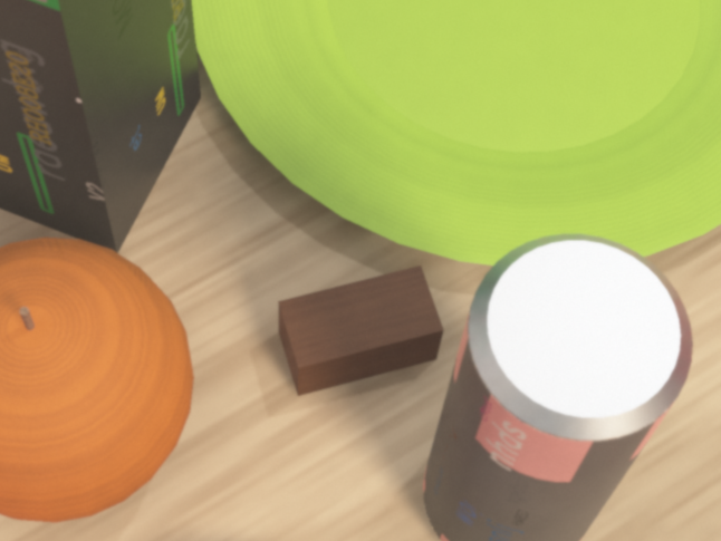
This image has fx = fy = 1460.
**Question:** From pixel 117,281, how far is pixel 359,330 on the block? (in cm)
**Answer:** 8.4cm.

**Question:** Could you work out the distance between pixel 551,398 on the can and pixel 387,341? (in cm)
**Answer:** 12.8cm.

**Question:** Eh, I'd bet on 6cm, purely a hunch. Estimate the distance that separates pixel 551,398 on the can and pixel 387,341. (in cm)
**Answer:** 12.8cm.

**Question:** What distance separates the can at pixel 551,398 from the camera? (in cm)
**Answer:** 33.2cm.

